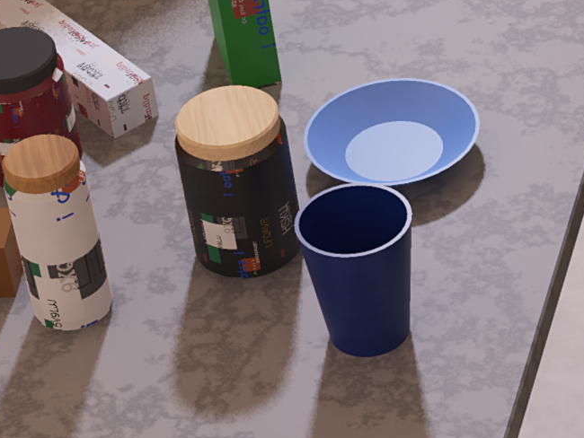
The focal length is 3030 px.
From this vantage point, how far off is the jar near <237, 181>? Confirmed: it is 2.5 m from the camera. 2.5 m
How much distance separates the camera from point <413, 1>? 2.86 m
